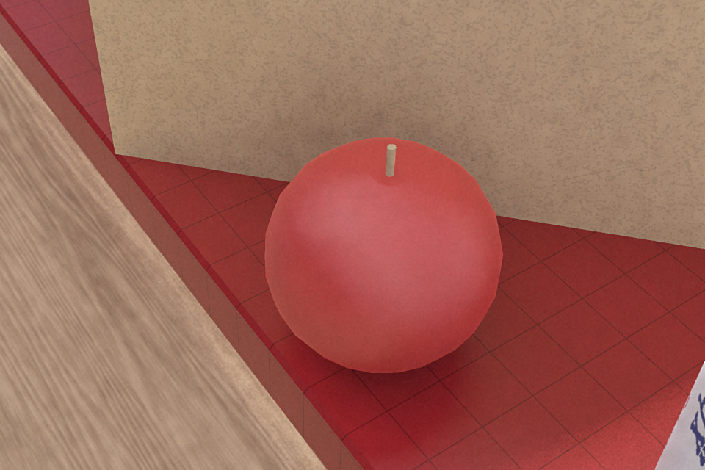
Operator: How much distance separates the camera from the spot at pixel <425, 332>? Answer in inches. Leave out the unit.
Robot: 11.5
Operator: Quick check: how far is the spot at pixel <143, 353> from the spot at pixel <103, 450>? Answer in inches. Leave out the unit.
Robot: 5.5
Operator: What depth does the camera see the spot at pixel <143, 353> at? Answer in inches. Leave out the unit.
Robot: 48.8
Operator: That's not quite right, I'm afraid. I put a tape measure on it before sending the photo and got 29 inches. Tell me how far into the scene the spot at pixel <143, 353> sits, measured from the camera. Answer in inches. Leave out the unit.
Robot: 29
